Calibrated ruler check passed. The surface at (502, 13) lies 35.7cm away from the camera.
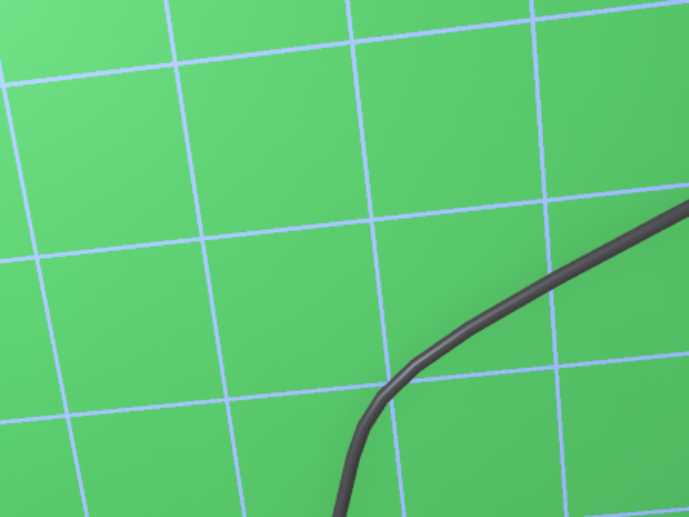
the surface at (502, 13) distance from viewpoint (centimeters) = 35.7
